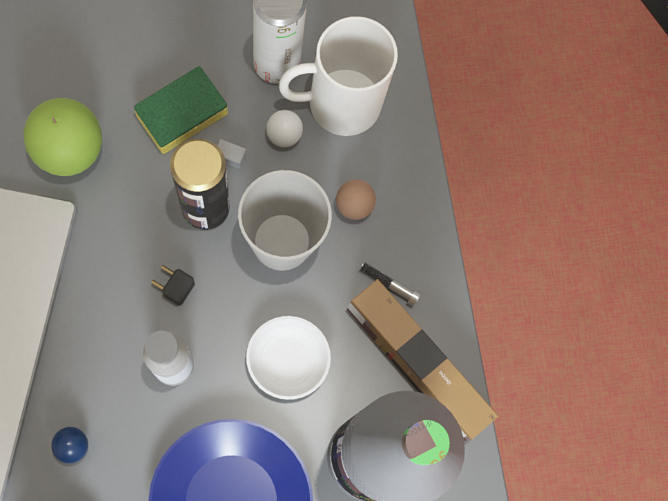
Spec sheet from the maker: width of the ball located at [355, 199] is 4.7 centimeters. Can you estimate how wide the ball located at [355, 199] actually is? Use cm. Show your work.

Physical span = 4.7 cm (from the question)
So the width is 4.7 cm.
